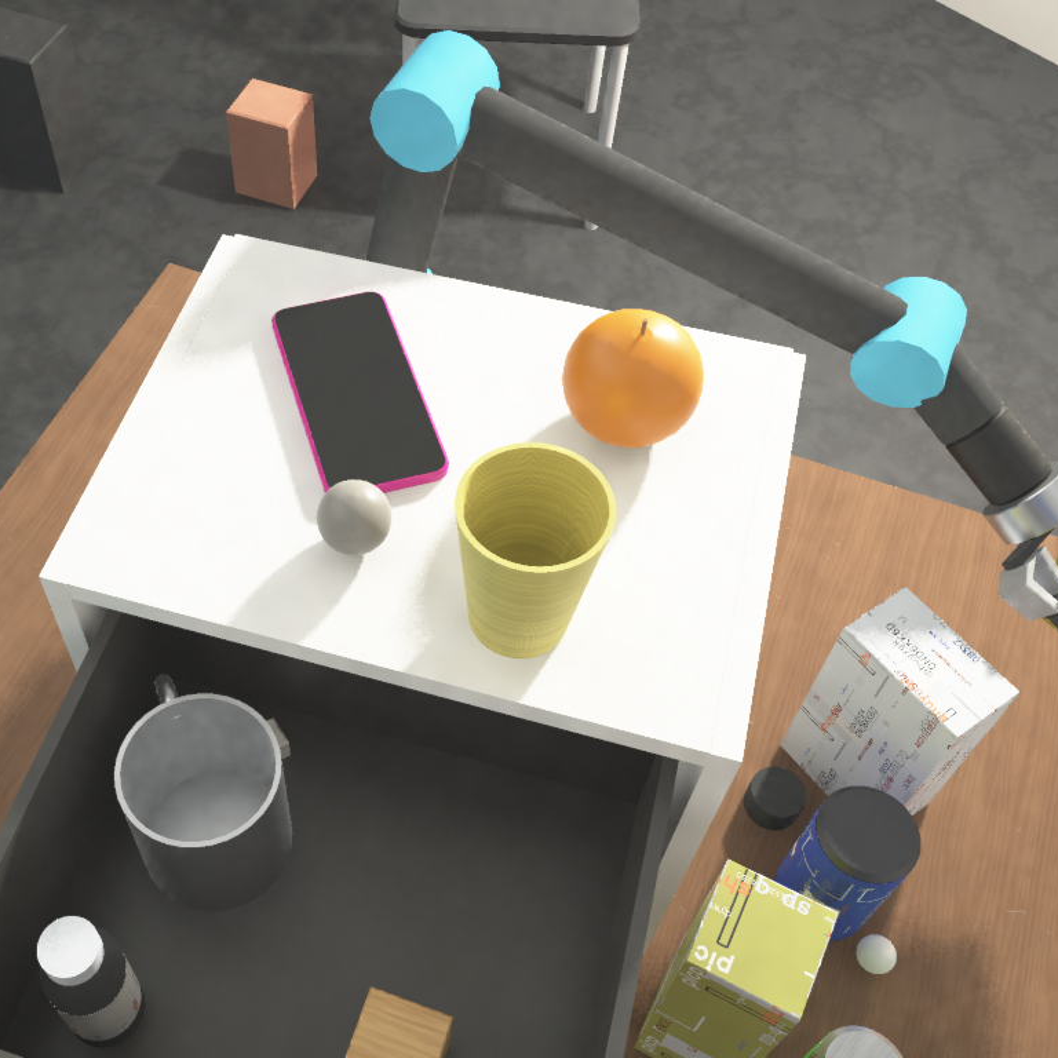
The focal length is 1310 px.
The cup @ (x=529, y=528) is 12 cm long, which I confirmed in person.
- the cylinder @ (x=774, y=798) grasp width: 4 cm.
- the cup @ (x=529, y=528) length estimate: 12 cm.
